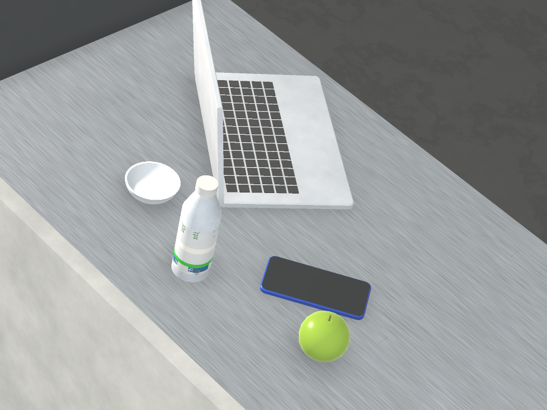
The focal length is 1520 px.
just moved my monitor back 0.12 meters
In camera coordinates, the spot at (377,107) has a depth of 3.7 meters.
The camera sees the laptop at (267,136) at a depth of 2.4 meters.
